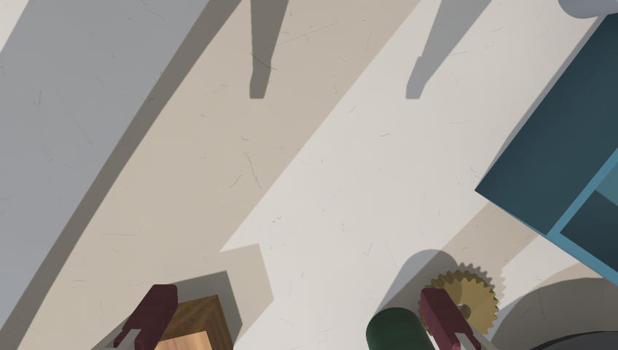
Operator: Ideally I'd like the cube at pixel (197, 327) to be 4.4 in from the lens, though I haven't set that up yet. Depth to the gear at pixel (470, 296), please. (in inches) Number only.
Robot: 9
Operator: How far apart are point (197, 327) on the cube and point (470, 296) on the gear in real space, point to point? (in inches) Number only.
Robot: 5.7
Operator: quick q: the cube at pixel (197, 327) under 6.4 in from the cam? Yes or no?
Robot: no
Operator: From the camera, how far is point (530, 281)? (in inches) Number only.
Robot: 9.4
